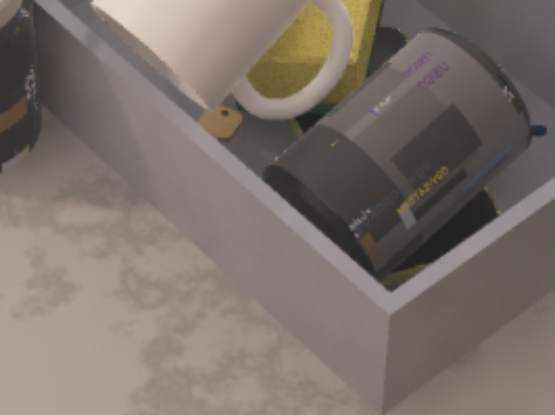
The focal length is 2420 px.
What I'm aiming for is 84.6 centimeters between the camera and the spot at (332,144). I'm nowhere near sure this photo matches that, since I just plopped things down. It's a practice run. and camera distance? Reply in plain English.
The distance between the lens and the spot at (332,144) is 108.9 centimeters.
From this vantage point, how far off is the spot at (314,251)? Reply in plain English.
The spot at (314,251) is at a depth of 106.2 centimeters.
